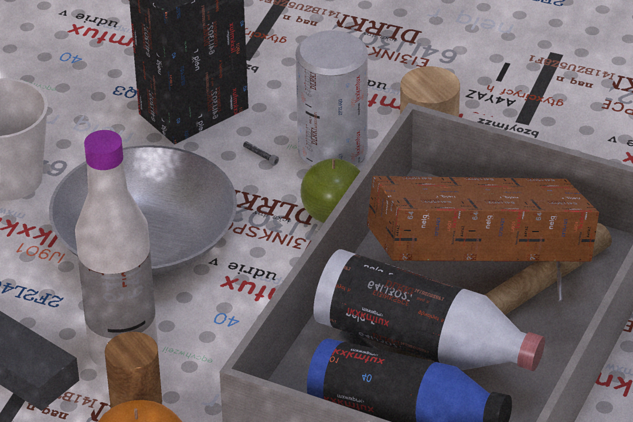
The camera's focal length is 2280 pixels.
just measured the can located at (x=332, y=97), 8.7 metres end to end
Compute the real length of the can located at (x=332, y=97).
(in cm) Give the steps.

8.7 metres can't be right, so I'll go by the picture.
Depth ~ 211.5 cm
Edge pixels: (331, 30), (331, 158)
Size in pixels = 158 - 30 = 128 px
True size = depth * size in pixels / focal length = 211.5 * 128 / 2280 = 11.9 cm
